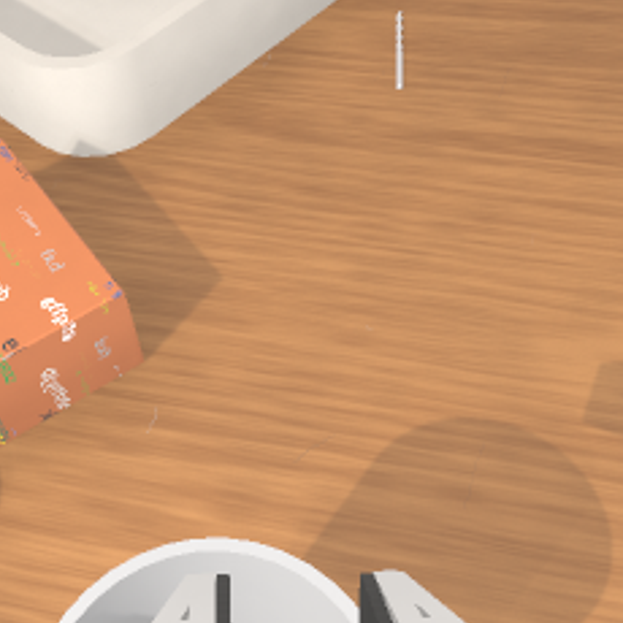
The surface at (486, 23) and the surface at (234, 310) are 22cm apart.
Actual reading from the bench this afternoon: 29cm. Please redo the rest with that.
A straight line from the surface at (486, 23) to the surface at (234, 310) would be 29cm long.
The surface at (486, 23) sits 60cm from the camera.
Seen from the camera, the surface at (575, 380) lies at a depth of 43cm.
